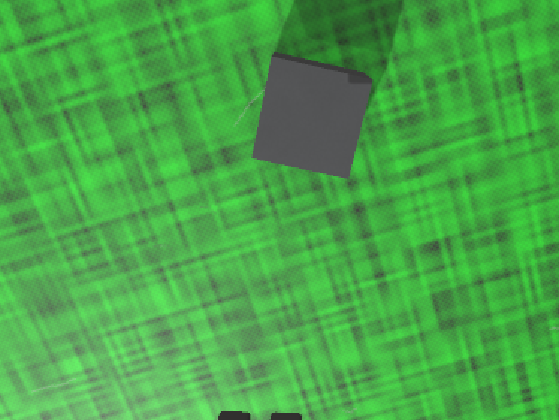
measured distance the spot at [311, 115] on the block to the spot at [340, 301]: 3.1 in
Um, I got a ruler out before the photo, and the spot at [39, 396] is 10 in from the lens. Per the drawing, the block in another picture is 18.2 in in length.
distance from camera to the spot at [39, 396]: 10 in
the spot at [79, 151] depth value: 9.1 in
